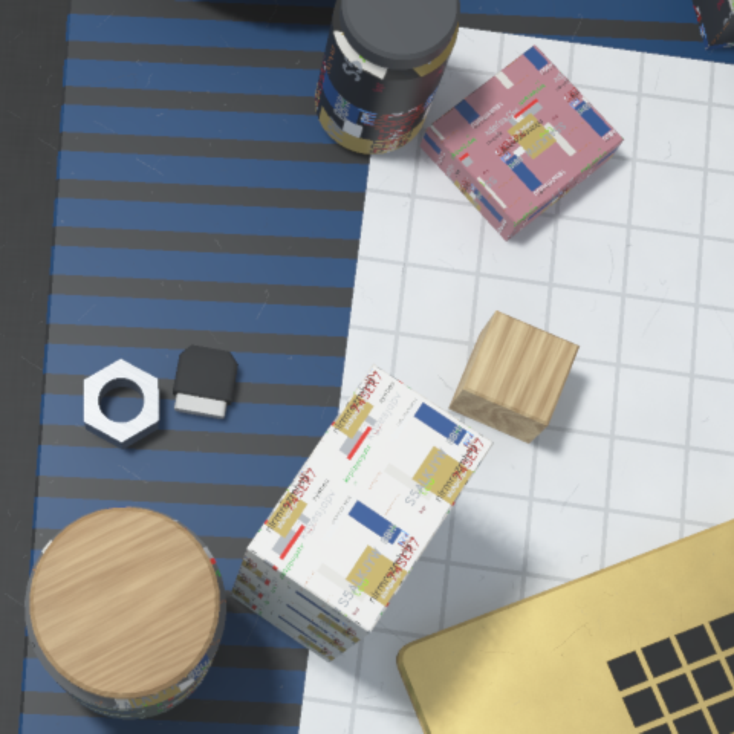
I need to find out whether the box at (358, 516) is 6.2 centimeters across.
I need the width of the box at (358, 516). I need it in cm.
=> 6 centimeters
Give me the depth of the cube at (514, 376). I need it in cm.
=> 80.7 centimeters
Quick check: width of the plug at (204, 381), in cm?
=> 3 centimeters
